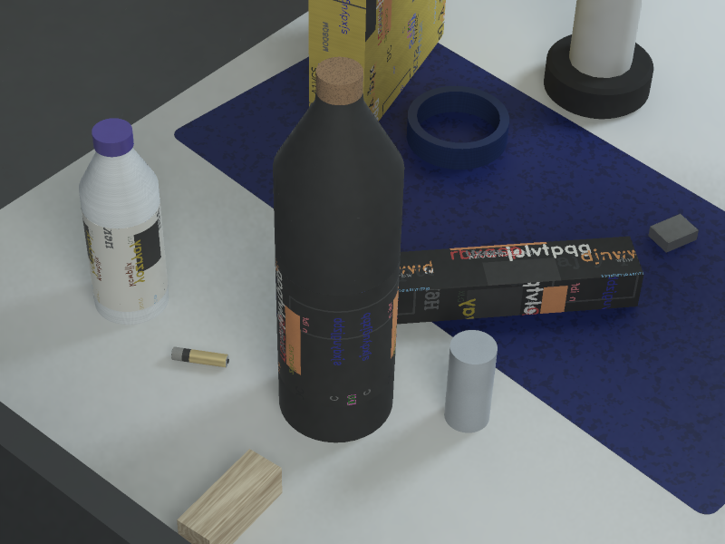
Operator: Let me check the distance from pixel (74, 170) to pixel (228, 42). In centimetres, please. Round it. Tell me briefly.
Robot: It's about 150 cm.
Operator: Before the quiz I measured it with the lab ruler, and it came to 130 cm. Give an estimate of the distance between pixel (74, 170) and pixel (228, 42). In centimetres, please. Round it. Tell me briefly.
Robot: That's given as 130 cm.
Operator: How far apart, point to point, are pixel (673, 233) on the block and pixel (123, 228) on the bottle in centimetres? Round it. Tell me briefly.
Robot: It comes to 41 cm.
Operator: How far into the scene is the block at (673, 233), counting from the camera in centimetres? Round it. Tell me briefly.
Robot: Depth: 114 cm.
